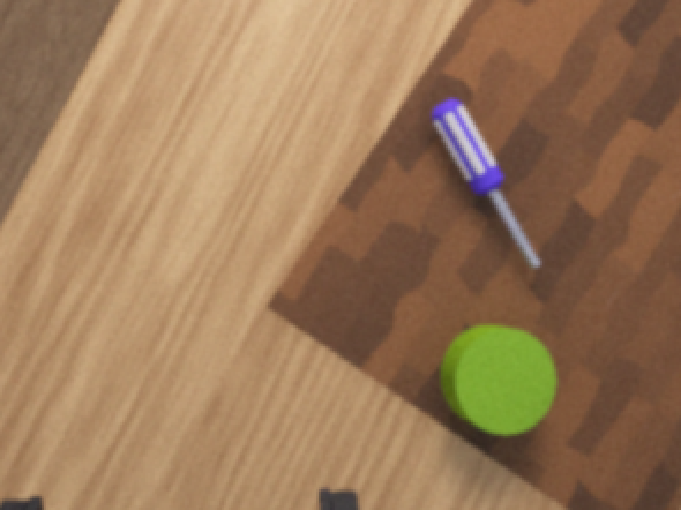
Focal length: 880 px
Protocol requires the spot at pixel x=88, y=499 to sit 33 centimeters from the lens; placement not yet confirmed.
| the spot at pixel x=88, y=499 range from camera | 38.3 centimeters |
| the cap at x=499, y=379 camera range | 39.3 centimeters |
